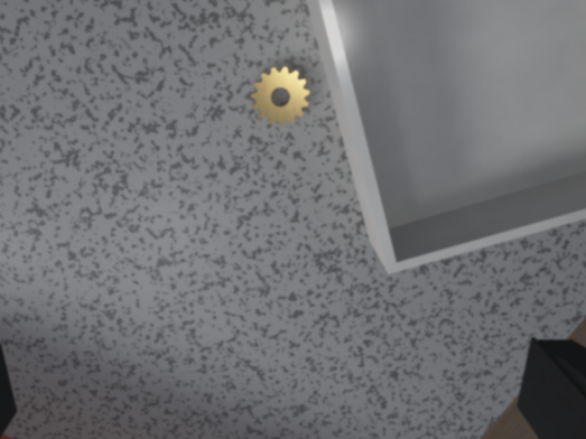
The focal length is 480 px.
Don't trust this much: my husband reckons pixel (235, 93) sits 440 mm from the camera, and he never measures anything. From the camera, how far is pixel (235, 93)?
360 mm
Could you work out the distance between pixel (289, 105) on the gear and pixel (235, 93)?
42 mm
